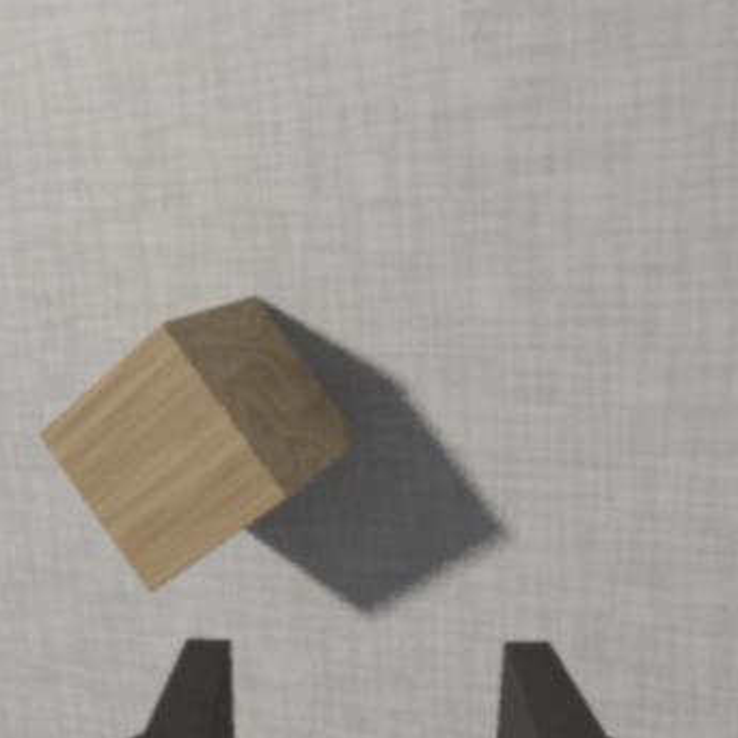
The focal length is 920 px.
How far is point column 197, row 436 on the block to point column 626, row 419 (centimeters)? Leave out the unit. 12.4
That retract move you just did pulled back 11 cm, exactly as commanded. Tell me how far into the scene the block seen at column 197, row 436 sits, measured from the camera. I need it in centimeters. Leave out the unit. 25.2
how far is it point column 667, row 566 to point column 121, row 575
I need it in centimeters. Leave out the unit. 19.7
